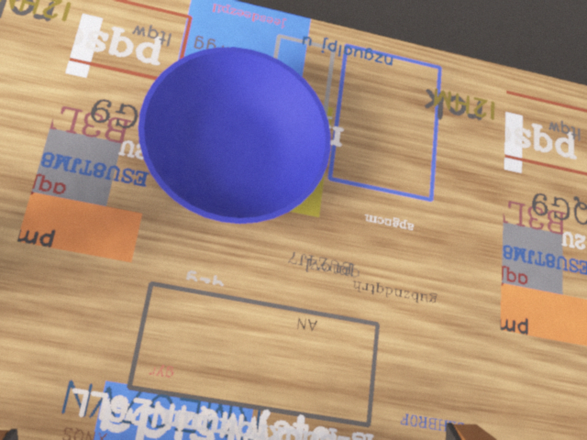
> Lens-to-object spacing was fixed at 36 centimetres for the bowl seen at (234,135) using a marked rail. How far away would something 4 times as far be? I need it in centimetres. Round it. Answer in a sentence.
Going by the figure you gave, it's 144 centimetres.
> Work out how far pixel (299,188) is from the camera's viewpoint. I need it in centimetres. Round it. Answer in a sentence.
Measured from the camera, pixel (299,188) is 34 centimetres away.
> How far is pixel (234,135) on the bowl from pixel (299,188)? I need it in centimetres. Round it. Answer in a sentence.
Pixel (234,135) on the bowl and pixel (299,188) are 5 centimetres apart.
